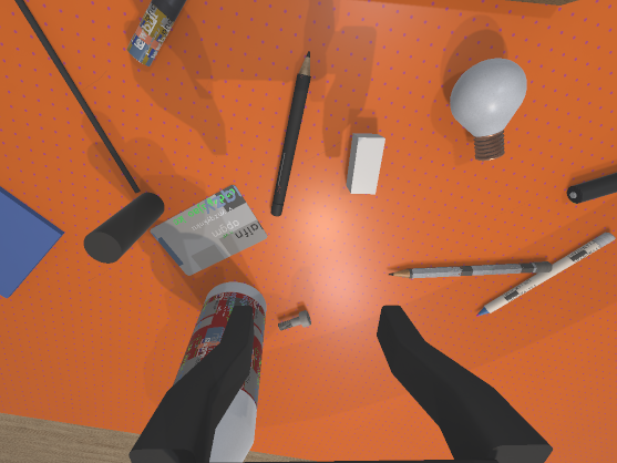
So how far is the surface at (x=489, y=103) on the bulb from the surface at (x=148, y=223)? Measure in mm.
Approximately 229 mm
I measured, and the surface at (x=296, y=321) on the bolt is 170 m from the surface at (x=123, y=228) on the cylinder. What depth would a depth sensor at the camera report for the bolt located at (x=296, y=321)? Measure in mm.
Approximately 277 mm
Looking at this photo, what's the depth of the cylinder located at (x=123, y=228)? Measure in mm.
Approximately 172 mm
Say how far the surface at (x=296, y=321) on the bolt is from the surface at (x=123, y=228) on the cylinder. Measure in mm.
That 170 m doesn't fit this picture. I'd estimate 172 mm.
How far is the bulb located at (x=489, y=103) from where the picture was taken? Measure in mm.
Approximately 177 mm
